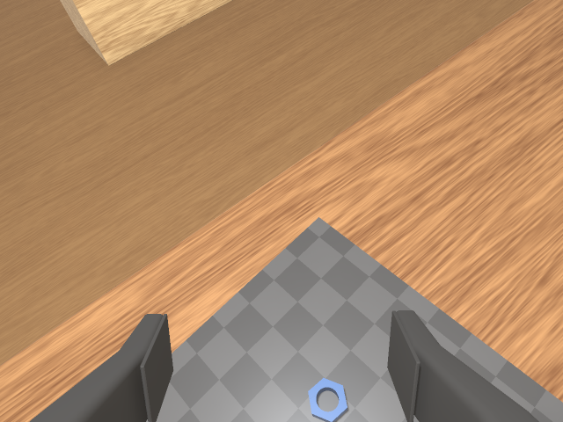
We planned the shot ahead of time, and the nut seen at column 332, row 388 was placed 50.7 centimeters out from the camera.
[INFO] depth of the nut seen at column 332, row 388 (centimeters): 50.7
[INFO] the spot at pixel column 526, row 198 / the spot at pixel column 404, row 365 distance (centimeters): 60.7
